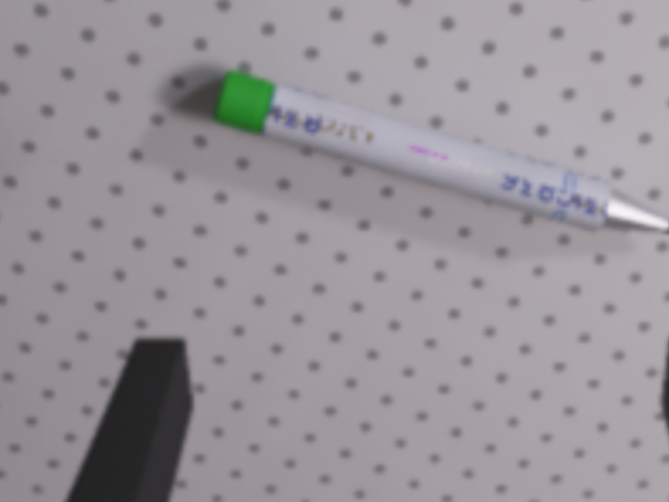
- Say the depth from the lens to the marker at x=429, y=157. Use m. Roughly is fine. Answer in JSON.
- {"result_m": 0.25}
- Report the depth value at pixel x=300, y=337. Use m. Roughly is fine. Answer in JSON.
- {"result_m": 0.3}
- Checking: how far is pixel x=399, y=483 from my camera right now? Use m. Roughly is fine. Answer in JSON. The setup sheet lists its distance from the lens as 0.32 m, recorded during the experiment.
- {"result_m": 0.32}
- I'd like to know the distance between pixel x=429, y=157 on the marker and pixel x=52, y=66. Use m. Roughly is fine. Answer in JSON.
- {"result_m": 0.09}
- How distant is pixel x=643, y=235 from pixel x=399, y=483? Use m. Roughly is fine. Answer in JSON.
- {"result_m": 0.1}
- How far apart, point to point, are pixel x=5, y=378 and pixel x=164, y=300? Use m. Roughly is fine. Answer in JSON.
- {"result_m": 0.05}
